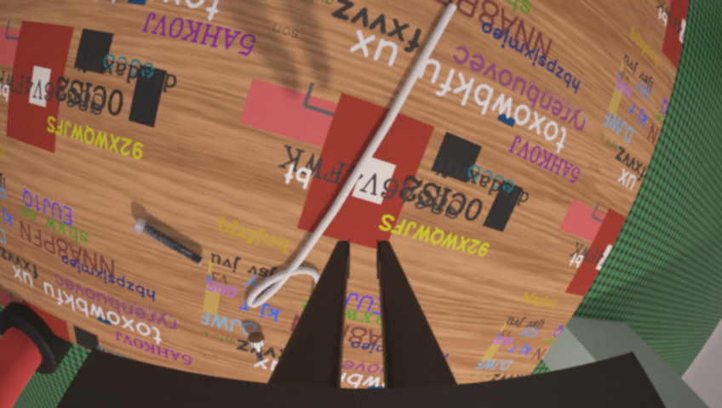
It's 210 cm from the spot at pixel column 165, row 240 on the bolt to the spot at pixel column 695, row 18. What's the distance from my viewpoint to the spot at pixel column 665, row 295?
about 148.9 cm
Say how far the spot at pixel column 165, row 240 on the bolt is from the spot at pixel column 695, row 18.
210 cm
